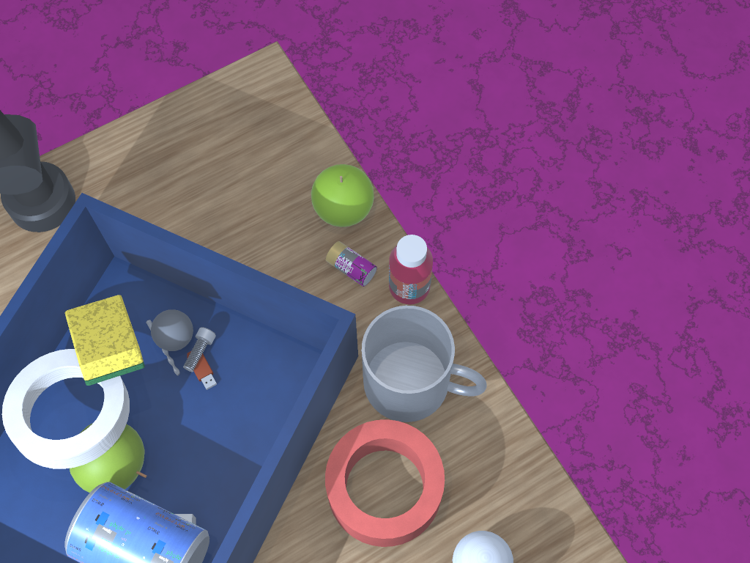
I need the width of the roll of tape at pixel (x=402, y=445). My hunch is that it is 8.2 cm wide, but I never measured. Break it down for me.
Distance ~ 96.7 cm
Edge pixels: (325, 483), (444, 483)
Size in pixels = 444 - 325 = 119 px
Focal length ~ 1020 px
True size = distance * size in pixels / focal length = 96.7 * 119 / 1020 = 11.3 cm
